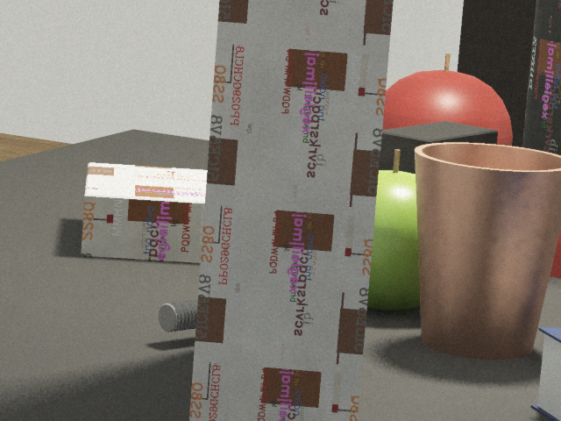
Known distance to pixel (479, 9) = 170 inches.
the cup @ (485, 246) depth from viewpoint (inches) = 50.1
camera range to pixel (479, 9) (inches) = 170
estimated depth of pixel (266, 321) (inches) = 39.3
